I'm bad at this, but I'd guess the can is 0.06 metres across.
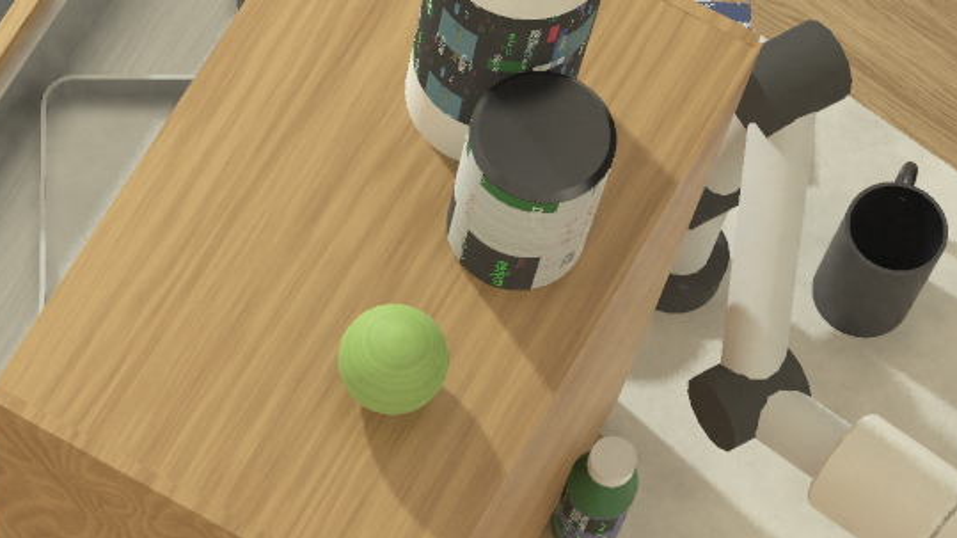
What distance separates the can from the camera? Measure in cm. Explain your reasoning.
Physical size ≈ 7.2 cm
Endpoints: (461, 158), (598, 203)
Size in the image = √((598 - 461)² + (203 - 158)²) = 144 px
Focal length ≈ 3280 px
Distance = focal length · physical size / size in the image = 3280 · 7.2 / 144 = 164.0 cm
